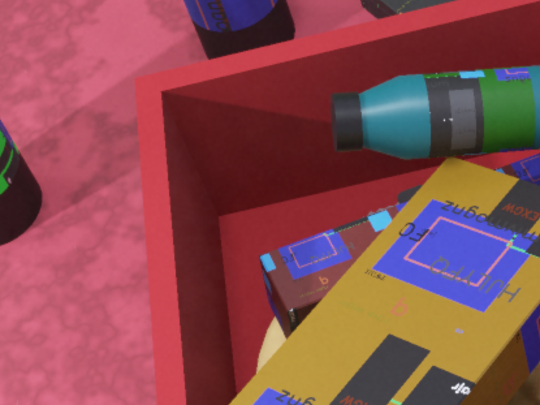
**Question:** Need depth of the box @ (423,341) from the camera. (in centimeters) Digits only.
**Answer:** 76.1

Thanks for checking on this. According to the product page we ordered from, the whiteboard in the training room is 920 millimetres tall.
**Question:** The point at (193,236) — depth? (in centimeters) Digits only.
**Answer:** 88.8

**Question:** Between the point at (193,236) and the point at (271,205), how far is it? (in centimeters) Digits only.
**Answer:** 10.1

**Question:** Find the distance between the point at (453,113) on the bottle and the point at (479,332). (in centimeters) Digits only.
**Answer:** 12.3

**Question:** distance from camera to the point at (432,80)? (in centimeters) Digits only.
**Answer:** 83.1

